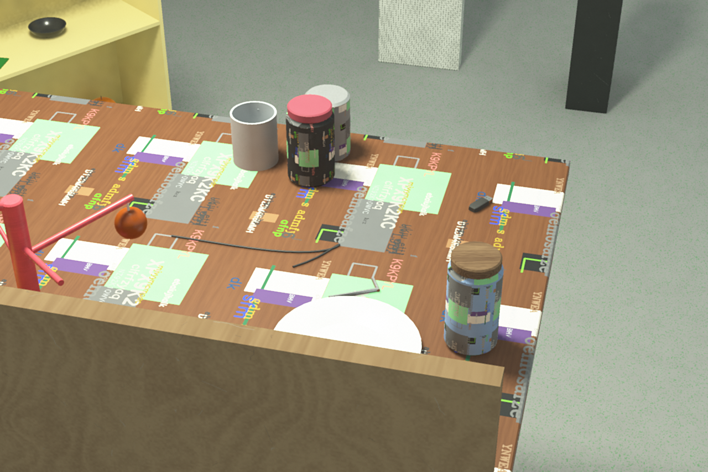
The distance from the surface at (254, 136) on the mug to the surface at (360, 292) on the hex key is 37 cm.
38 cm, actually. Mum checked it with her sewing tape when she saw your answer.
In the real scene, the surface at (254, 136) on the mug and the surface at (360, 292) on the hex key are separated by 38 cm, point to point.
